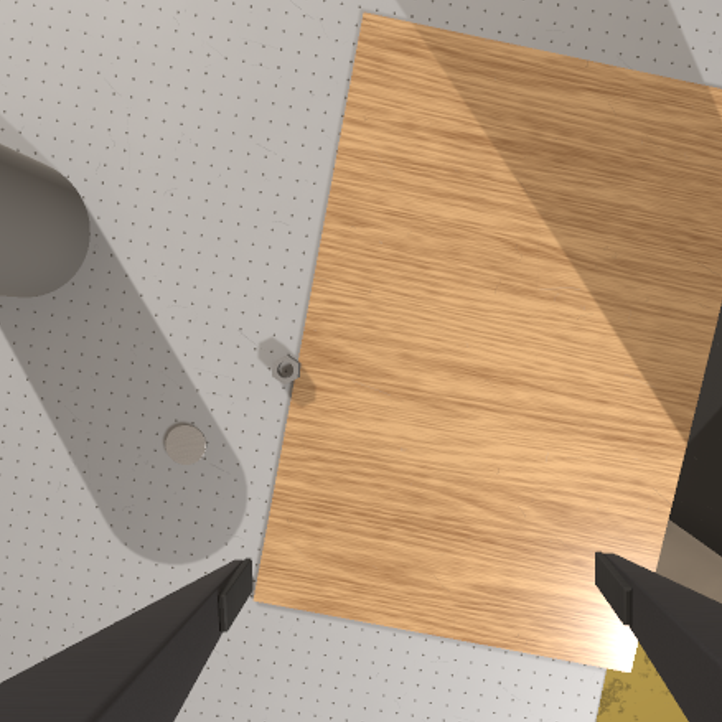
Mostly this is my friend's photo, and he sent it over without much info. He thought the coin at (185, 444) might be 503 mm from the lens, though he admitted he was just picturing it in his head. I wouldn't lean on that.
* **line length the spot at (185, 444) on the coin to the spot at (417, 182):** 222 mm
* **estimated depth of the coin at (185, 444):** 383 mm
